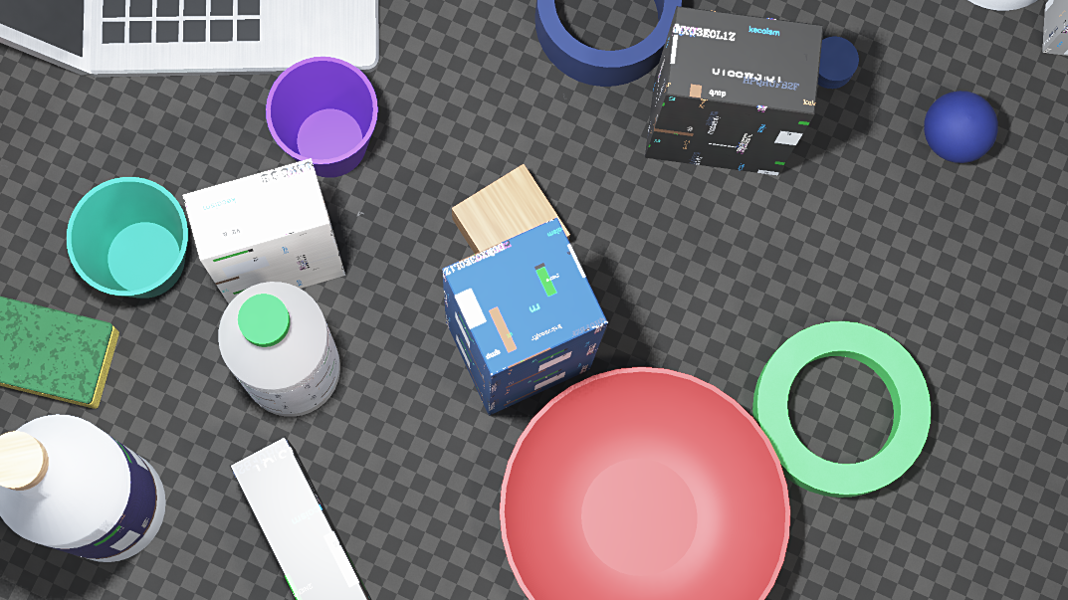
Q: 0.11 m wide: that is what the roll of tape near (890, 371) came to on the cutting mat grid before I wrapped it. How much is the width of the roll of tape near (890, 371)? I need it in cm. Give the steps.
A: Physical size ≈ 11.0 cm (given)
So the width is 11.0 cm.
